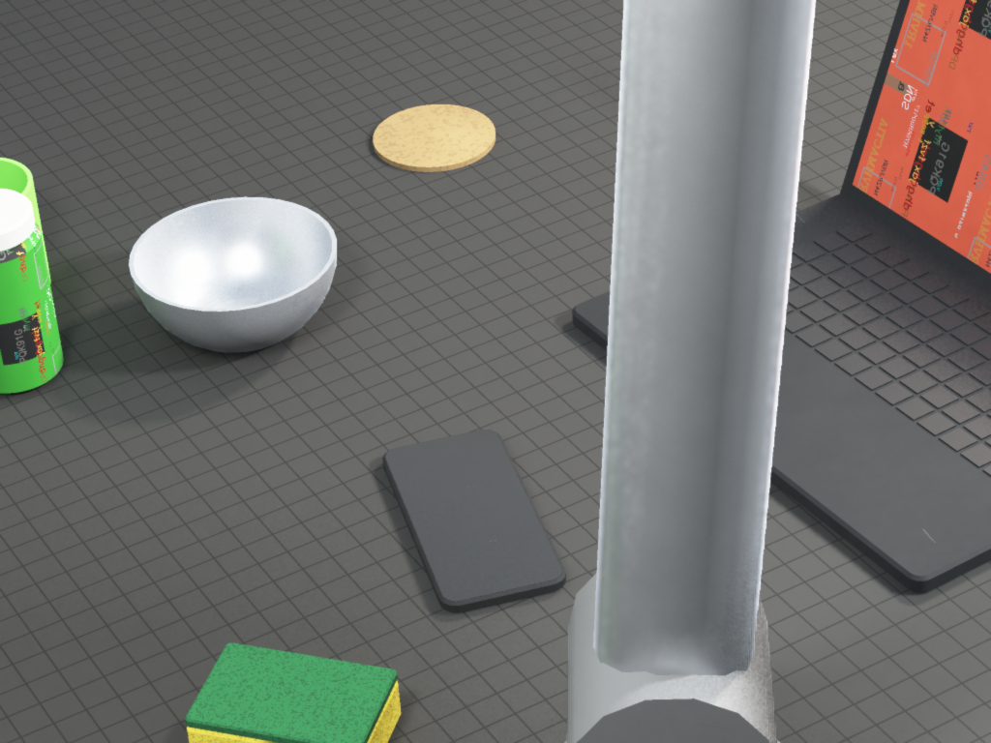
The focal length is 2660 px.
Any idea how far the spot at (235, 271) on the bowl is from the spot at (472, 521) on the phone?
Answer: It comes to 31 cm.
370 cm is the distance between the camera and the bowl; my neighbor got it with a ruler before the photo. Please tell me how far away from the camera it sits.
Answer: The depth is 370 cm.
